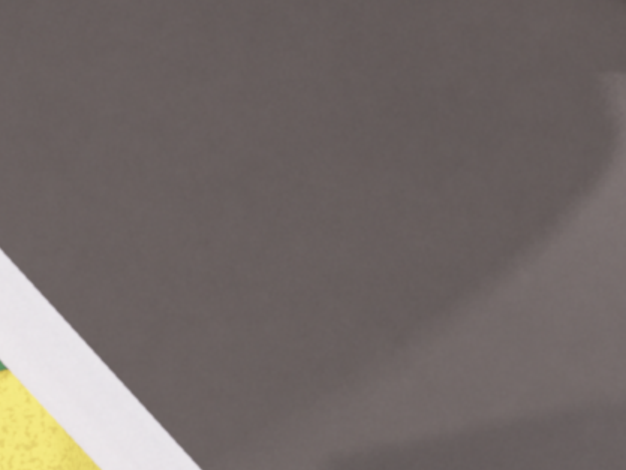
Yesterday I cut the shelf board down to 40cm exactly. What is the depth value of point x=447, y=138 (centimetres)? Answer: Approx. 51.4 cm
